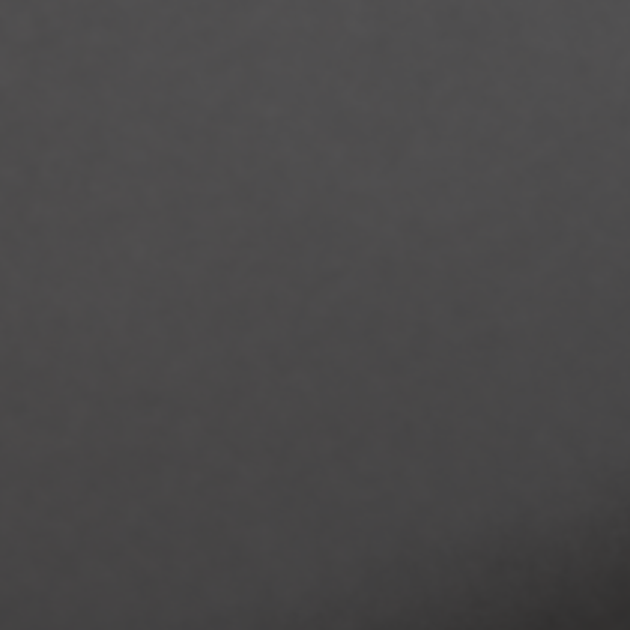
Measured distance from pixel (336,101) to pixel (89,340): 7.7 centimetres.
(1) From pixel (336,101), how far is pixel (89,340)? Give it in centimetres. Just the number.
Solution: 7.7
